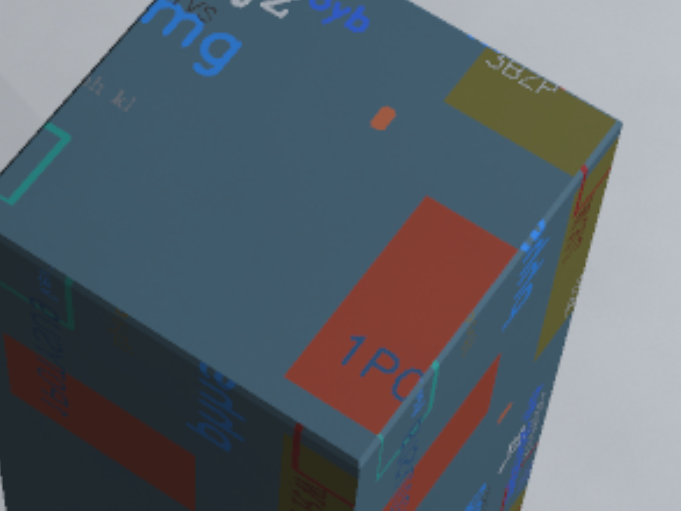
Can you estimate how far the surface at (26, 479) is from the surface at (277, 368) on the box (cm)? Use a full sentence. Taking depth into account, the surface at (277, 368) on the box and the surface at (26, 479) are 9.7 cm apart.
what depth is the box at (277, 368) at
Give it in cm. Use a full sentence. The scene depth at the box at (277, 368) is 37.4 cm.
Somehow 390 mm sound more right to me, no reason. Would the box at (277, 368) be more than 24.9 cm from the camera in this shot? yes
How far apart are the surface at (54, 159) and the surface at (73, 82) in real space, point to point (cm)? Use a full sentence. Taking depth into account, the surface at (54, 159) and the surface at (73, 82) are 24.6 cm apart.
